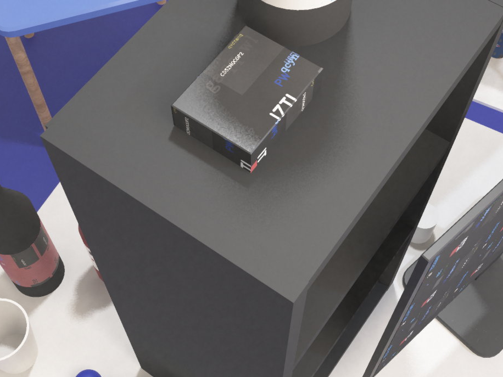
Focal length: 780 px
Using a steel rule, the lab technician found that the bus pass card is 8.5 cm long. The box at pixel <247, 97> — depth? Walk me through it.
True size: about 9.1 cm
Edges: (205, 145), (286, 48)
Apparent size = sqrt((286 - 205)^2 + (145 - 48)^2) = 126 px
Distance from the camera = focal length * true size / apparent size = 780 * 9.1 / 126 = 56.3 cm
